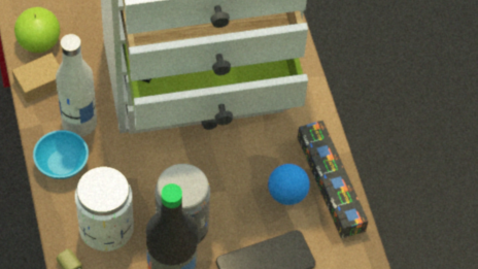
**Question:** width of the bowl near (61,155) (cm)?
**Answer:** 9 cm

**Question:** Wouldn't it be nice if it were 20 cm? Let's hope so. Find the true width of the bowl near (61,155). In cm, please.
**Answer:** 9 cm

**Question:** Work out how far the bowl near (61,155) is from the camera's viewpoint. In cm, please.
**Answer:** 230 cm

